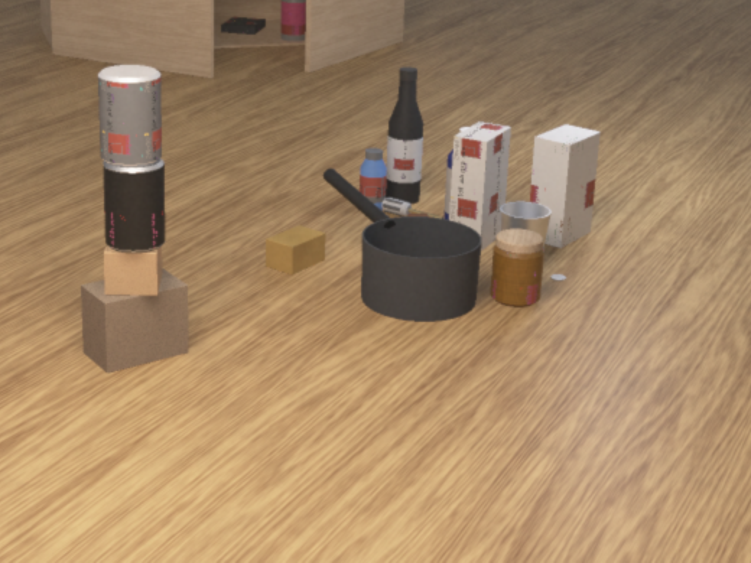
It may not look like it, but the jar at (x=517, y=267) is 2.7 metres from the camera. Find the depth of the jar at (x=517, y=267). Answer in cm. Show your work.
Distance from the camera ≈ 270.0 cm (as stated)
No estimate is needed, so the answer is 270.0 cm.
